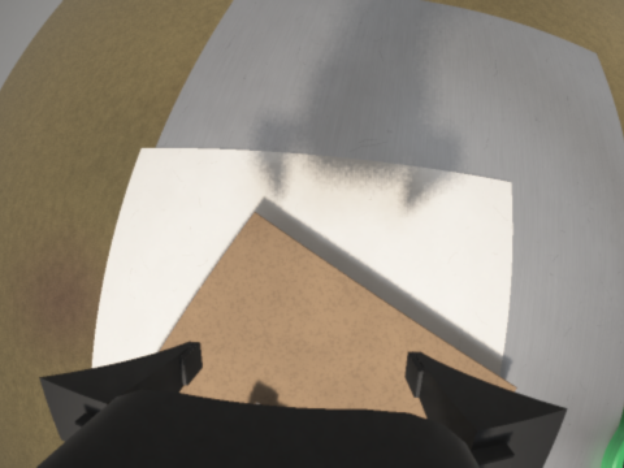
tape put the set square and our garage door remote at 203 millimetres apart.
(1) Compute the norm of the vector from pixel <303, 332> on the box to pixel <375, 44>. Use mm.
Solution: About 310 millimetres, straight-line.
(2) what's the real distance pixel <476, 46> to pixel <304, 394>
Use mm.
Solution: Close to 405 millimetres.
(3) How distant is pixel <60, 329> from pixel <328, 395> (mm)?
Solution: 1747 millimetres or so.
